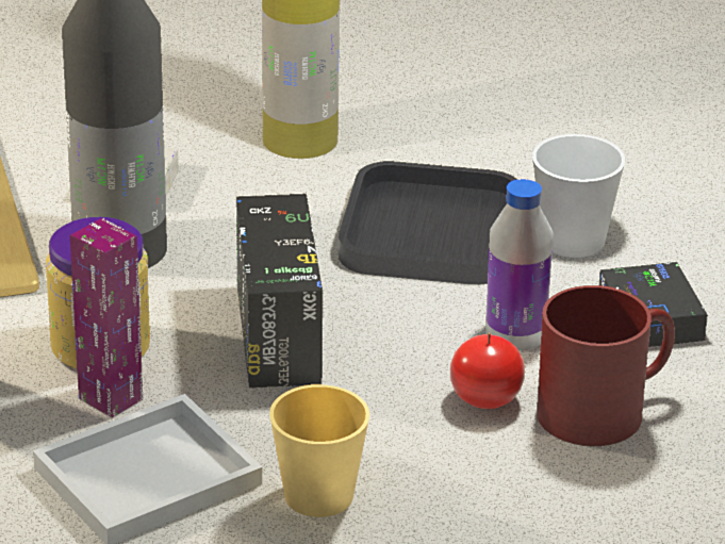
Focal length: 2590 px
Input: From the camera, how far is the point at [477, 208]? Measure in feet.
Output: 8.2
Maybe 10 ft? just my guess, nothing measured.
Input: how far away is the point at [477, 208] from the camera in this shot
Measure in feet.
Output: 8.2
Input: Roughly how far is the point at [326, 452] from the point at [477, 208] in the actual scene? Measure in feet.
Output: 1.7
